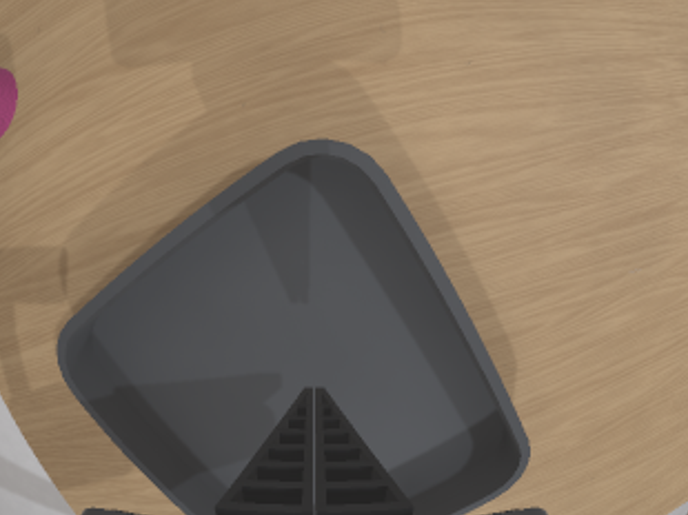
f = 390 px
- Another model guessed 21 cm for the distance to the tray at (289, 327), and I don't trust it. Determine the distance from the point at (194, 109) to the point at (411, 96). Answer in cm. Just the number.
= 10.3
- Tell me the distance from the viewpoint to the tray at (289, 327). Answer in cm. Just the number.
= 18.7
